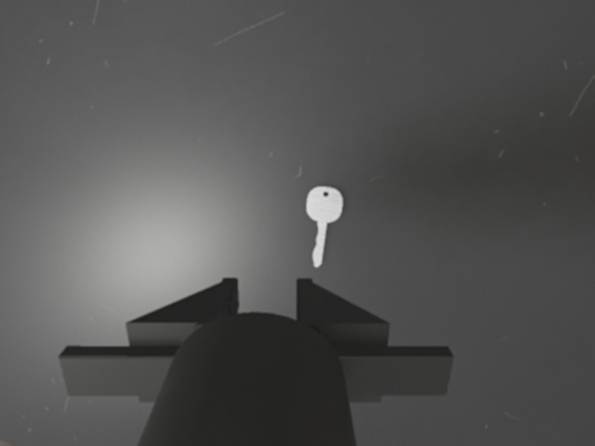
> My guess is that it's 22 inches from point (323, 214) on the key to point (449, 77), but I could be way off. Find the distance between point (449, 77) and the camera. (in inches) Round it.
10 inches.
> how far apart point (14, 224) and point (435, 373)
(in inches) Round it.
13 inches.
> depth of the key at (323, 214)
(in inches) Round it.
11 inches.
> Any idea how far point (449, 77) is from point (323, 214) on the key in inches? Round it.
5 inches.
